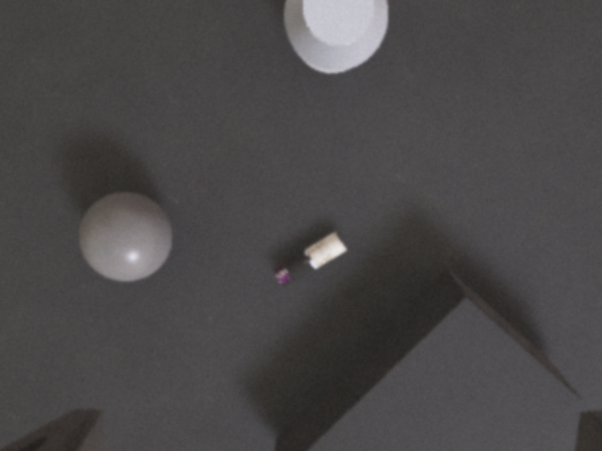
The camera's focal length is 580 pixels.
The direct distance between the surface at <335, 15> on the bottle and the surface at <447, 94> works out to 15 cm.
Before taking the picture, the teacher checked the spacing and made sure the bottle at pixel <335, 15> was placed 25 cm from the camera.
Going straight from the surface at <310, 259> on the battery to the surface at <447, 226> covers 10 cm.
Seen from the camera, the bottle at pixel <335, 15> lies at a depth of 25 cm.
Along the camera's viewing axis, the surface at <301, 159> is 39 cm out.
